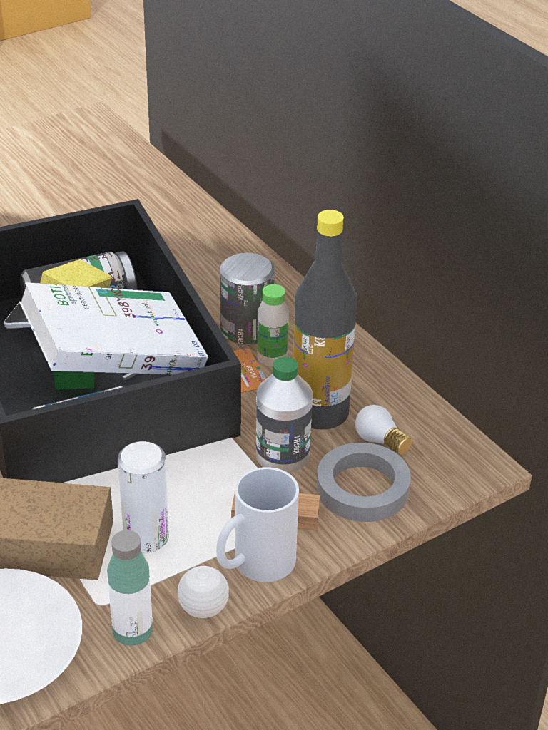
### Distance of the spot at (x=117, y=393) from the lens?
Around 1.59 m

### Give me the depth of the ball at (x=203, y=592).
Around 1.45 m

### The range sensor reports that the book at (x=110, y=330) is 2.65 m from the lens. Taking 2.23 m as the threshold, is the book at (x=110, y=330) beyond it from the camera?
Yes

